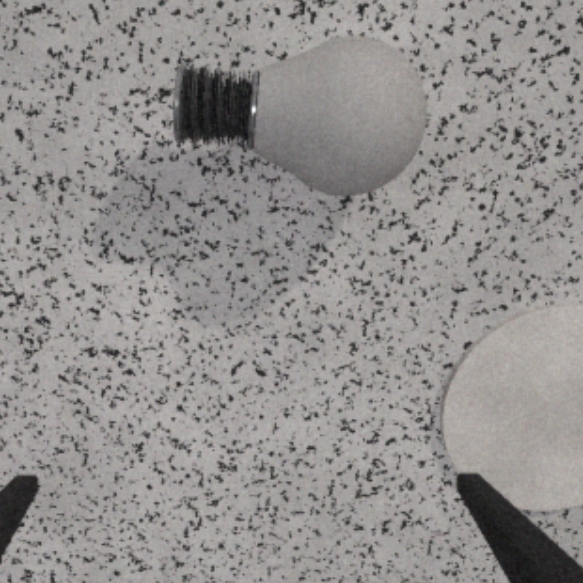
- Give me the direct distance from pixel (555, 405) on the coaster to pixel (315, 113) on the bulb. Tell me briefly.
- roughly 16 cm
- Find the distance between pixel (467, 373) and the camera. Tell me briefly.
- It's roughly 24.7 cm from the lens.
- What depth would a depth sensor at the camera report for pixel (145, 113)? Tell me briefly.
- About 22 cm from the camera.
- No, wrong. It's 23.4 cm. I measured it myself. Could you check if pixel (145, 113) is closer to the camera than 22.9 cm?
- no
